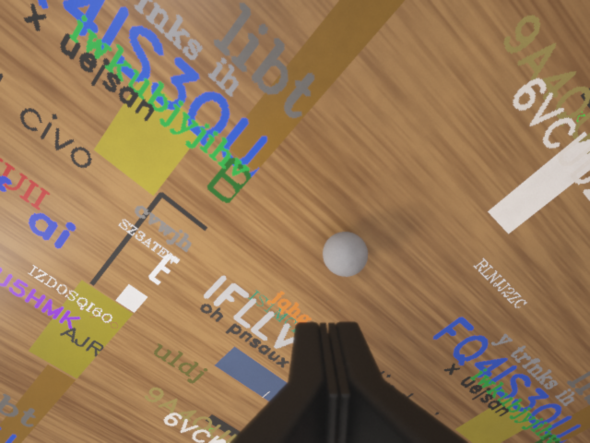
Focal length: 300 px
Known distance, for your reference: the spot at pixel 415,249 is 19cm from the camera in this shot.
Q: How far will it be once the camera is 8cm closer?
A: 11cm.
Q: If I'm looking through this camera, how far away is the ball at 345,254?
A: 16.4cm.
